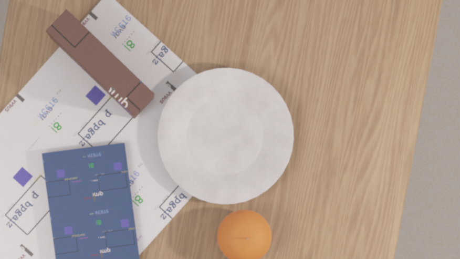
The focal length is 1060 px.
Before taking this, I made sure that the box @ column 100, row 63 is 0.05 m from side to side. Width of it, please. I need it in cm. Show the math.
Real size: about 5.0 cm, as given
No estimate is needed, so the answer is 5.0 cm.
